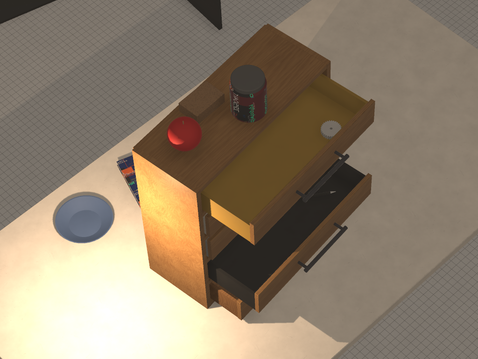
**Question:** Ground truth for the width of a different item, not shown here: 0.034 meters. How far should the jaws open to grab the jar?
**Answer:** 0.09 meters

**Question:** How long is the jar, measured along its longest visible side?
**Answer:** 0.14 meters

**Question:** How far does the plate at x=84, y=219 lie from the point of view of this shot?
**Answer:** 3.99 meters

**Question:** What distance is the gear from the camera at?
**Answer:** 3.63 meters

